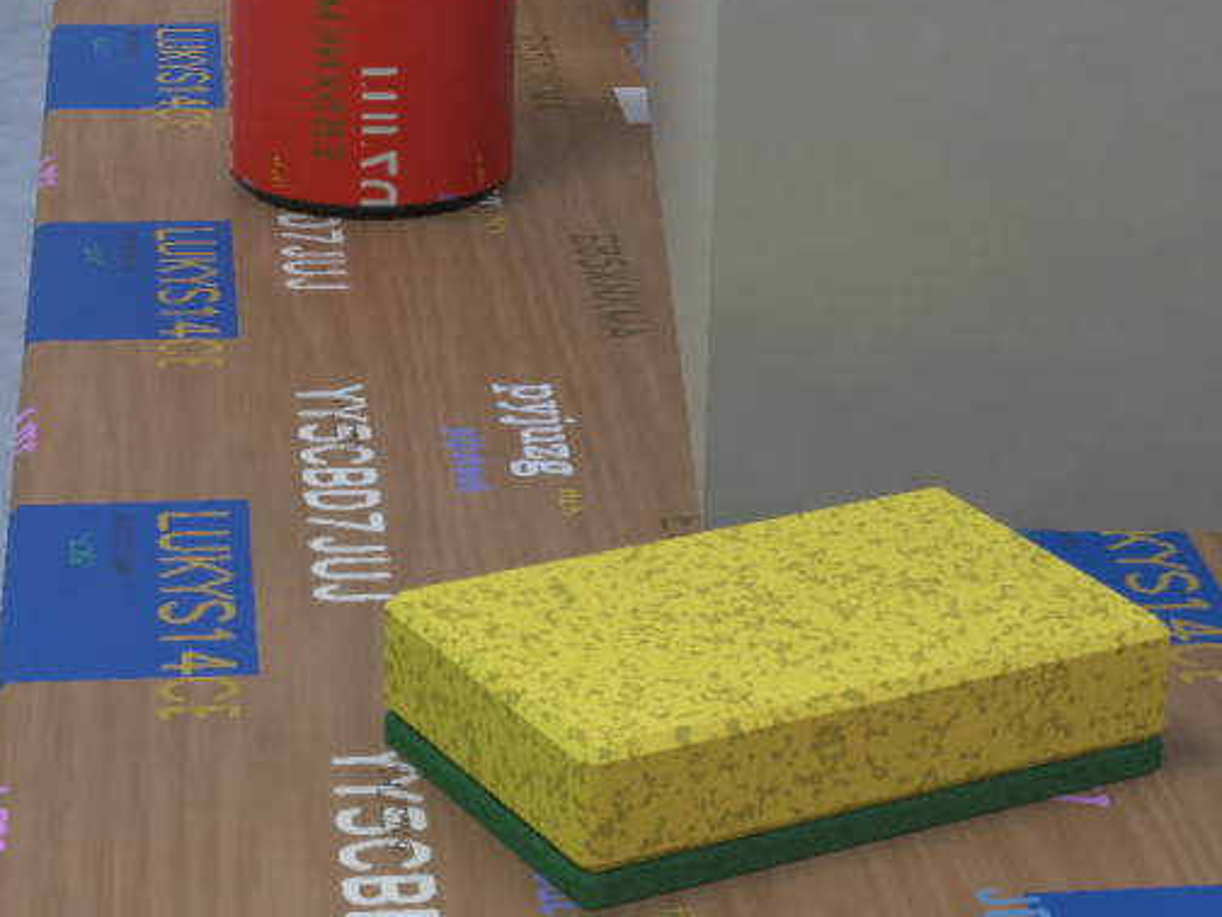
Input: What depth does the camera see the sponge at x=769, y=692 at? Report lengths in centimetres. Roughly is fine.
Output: roughly 65 centimetres
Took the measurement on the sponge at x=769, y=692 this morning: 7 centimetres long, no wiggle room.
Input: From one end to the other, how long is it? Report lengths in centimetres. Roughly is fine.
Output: 7 centimetres
